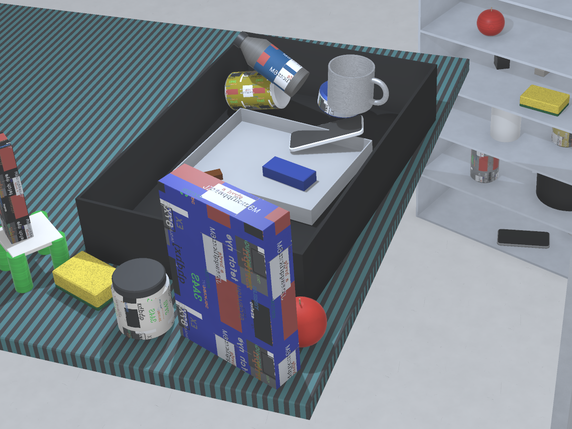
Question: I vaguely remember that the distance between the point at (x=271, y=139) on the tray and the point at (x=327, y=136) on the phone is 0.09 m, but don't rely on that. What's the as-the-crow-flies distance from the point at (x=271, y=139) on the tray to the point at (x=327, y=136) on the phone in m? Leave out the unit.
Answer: 0.12

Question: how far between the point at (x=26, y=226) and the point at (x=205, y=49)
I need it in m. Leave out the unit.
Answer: 0.78

